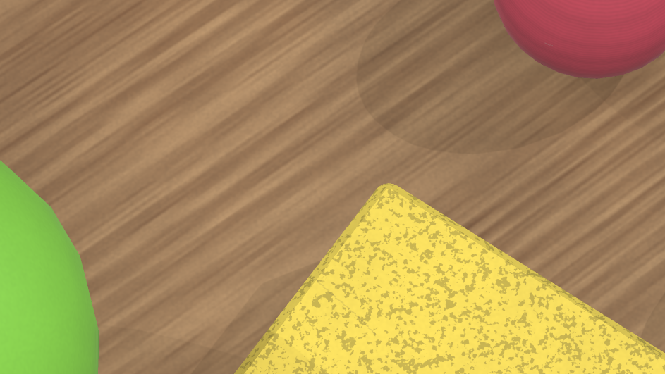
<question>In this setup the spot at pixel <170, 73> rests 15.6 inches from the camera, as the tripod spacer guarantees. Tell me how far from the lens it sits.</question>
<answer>15.6 inches</answer>
